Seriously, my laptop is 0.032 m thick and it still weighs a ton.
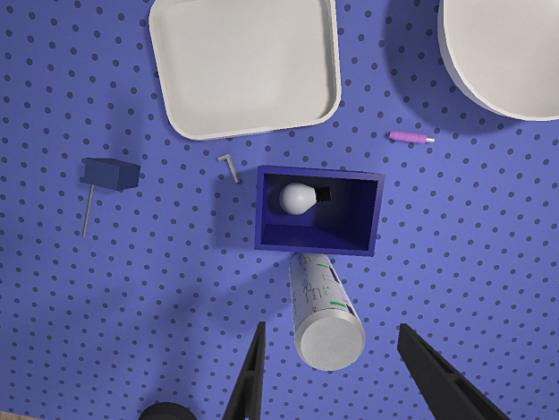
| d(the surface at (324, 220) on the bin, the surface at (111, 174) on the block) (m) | 0.235 |
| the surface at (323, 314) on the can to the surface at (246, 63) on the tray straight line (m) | 0.257 |
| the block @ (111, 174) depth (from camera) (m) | 0.249 |
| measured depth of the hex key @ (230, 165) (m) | 0.281 |
